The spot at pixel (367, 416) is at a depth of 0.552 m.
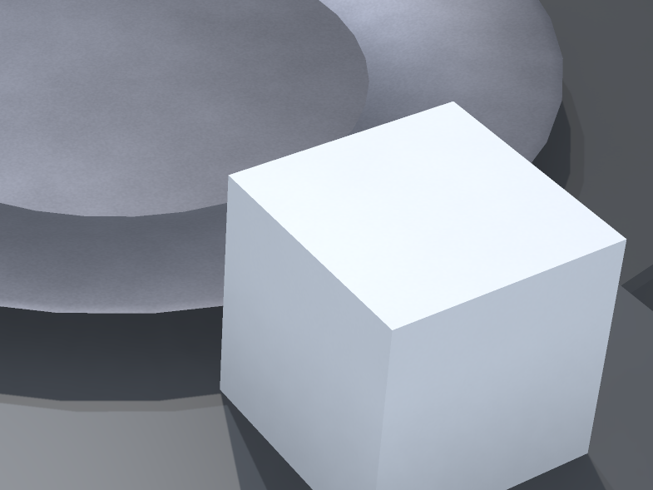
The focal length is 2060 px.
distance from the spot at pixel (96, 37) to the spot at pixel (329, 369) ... 0.255 m.
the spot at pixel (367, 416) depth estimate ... 0.552 m.
